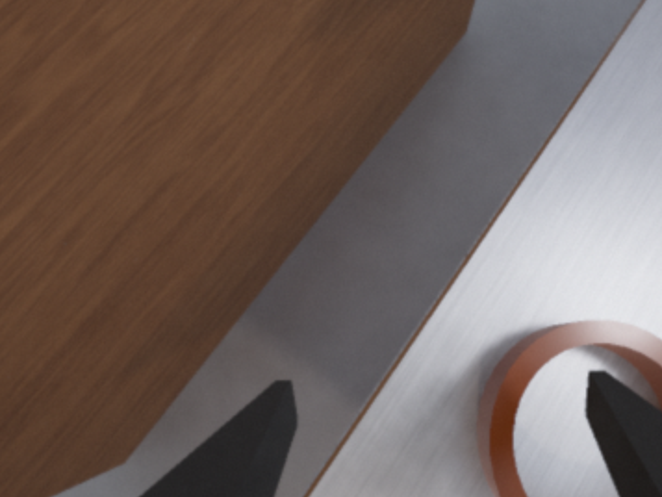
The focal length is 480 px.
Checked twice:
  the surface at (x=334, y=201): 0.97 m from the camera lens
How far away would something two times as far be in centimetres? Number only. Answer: 194
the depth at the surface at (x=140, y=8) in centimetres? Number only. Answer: 32.1
